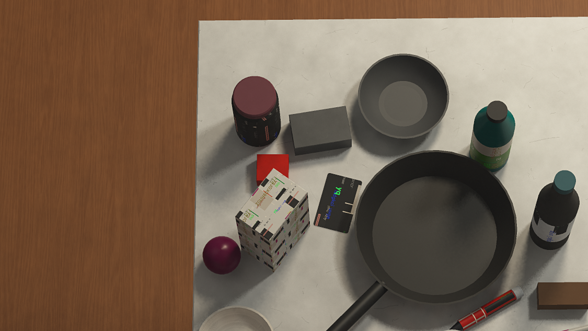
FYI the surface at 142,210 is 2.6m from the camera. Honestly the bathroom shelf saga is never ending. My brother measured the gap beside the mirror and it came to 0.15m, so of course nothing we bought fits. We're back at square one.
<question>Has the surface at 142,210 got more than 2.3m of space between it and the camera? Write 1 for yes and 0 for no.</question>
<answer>1</answer>
